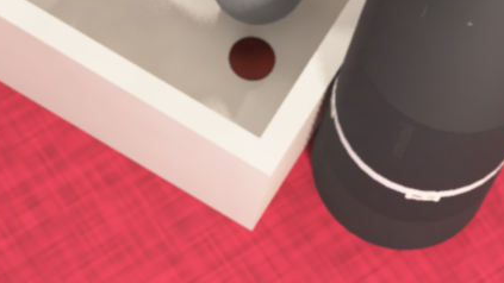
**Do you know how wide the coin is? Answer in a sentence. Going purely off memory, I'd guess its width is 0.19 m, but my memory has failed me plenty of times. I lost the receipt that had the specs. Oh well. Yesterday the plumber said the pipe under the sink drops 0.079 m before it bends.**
I'd put it at 0.022 m.

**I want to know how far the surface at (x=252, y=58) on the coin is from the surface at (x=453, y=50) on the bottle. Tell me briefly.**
0.253 m or so.

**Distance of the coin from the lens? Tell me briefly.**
1.372 m or so.

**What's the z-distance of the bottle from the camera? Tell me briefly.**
Close to 1.133 m.

